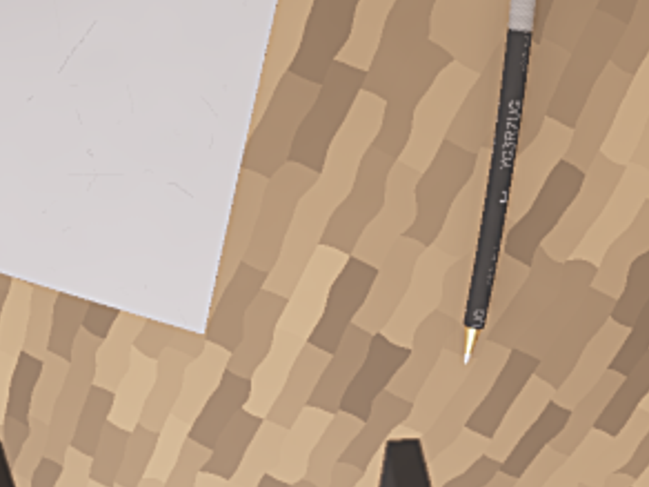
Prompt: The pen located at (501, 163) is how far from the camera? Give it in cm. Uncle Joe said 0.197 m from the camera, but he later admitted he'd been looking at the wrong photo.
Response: 25.7 centimeters.

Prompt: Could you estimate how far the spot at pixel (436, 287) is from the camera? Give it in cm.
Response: 28.6 centimeters.

